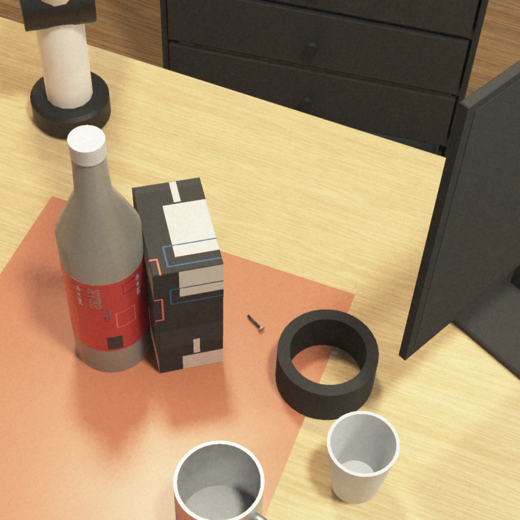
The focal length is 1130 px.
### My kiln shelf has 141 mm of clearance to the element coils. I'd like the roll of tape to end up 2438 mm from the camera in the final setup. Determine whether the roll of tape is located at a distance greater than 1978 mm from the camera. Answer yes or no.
no

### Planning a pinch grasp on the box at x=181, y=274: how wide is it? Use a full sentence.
Edge to edge, the box at x=181, y=274 spans 70 mm.

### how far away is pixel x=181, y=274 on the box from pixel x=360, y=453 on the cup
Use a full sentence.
The Euclidean distance from pixel x=360, y=453 on the cup to pixel x=181, y=274 on the box measures 247 mm.

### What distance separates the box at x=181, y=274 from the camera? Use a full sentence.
The distance between the lens and the box at x=181, y=274 is 1007 mm.

